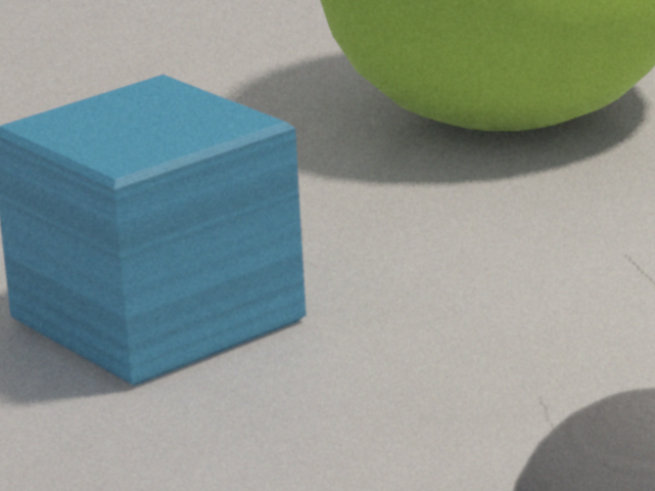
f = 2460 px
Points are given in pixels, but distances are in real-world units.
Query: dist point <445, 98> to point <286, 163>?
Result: 3.2 inches
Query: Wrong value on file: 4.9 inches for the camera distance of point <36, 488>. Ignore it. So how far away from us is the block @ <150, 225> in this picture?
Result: 16.9 inches
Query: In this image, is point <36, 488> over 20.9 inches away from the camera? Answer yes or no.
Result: no
